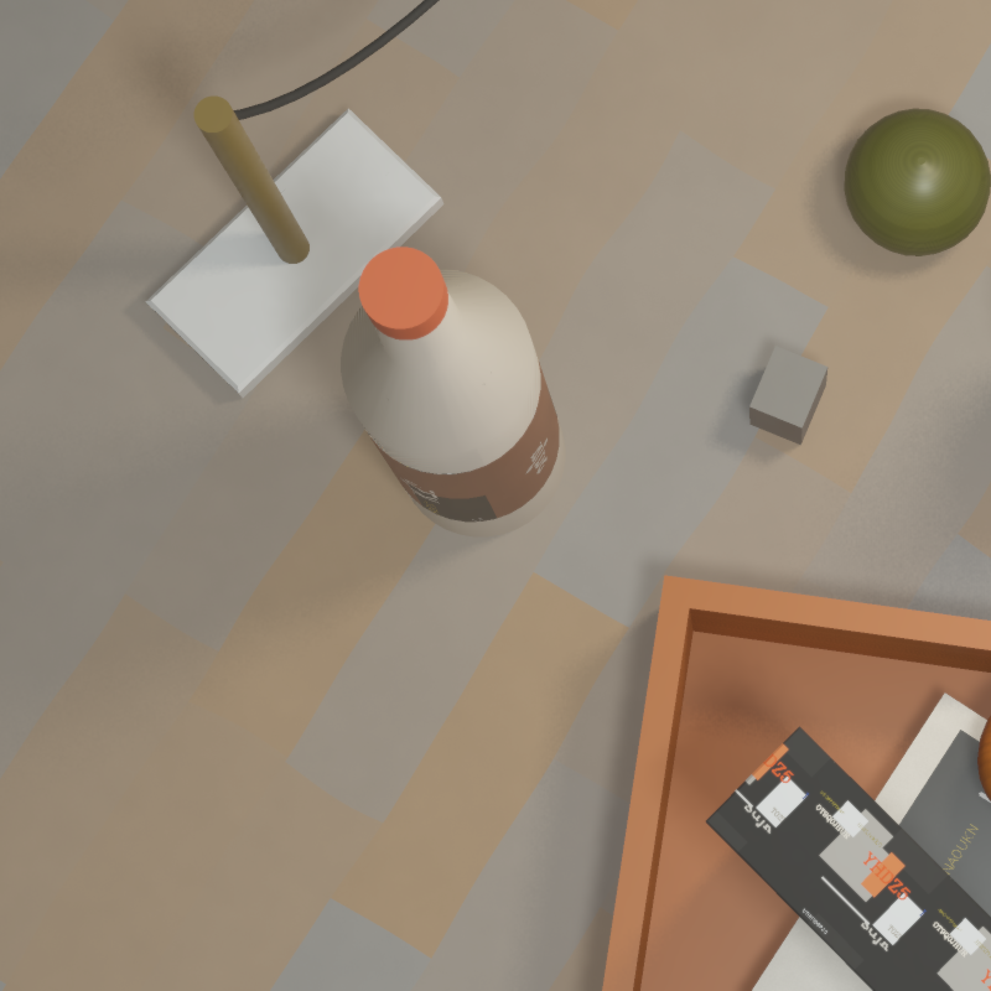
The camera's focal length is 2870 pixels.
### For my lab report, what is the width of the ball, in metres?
0.06 m

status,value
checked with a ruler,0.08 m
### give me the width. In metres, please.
According to the information above, 0.08 m.

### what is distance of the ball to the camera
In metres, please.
The depth is 1.57 m.

